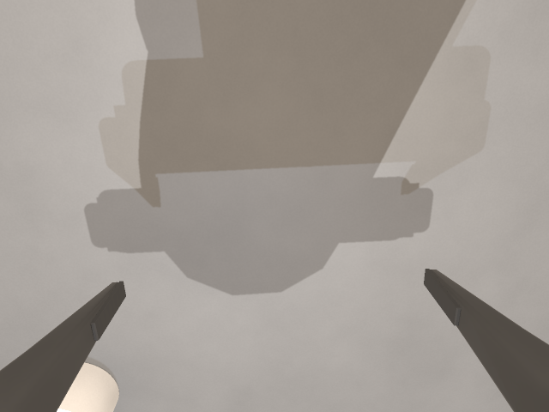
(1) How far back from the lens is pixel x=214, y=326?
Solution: 7.7in
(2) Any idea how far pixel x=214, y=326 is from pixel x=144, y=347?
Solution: 1.5in
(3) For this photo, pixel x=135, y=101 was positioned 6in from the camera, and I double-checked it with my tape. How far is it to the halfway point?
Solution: 3in
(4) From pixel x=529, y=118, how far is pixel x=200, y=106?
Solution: 5.5in
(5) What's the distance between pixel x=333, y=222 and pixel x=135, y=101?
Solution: 3.9in
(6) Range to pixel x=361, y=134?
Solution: 6.3in
